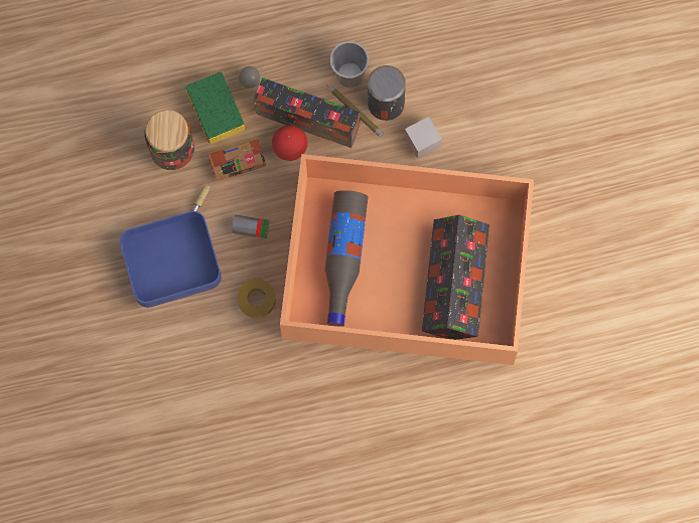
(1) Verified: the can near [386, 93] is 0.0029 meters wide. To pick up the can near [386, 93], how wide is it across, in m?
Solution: That 0.0029 meters doesn't fit this picture. I'd estimate 0.06 meters.
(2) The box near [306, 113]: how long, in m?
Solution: 0.19 meters
